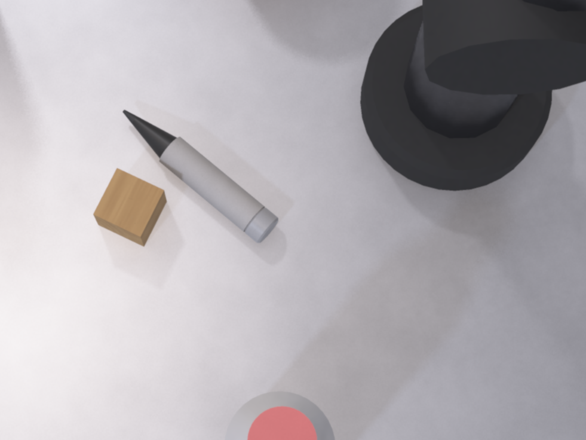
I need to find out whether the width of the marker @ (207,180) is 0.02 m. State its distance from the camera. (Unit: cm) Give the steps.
True span ≈ 1.8 cm
Edges: (186, 184), (207, 159)
Span in the image = sqrt((207 - 186)^2 + (184 - 159)^2) = 33 px
Focal length ≈ 1450 px
Depth = focal length * true span / span in the image = 1450 * 1.8 / 33 = 79.1 cm
